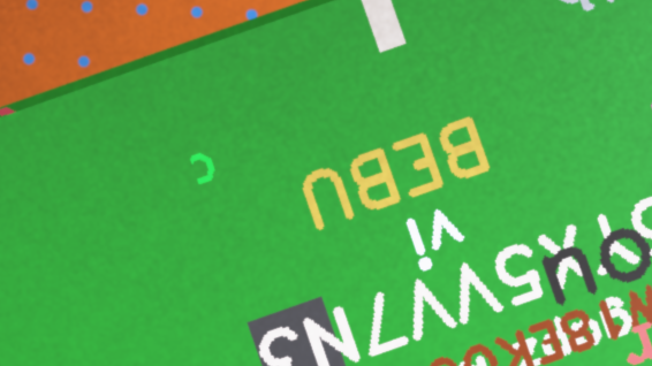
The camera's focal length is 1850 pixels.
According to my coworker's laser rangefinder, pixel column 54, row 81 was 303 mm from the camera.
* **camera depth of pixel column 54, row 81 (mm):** 303
